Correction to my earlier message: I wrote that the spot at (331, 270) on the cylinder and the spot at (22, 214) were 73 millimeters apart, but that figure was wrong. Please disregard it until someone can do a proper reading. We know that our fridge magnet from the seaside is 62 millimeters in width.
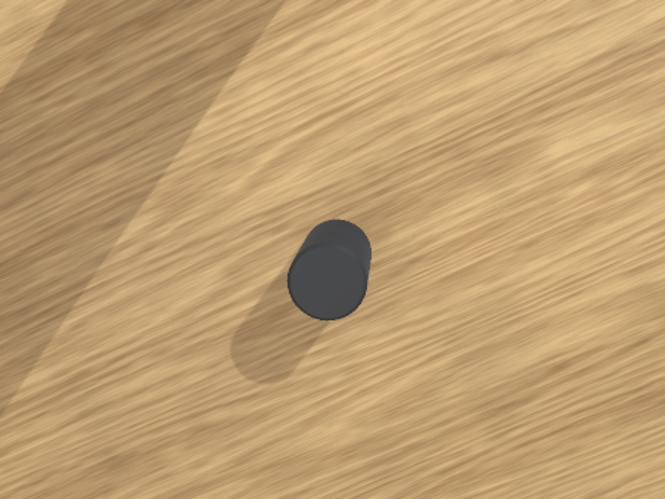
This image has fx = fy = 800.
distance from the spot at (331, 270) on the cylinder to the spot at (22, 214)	158 millimeters.
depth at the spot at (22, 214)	378 millimeters.
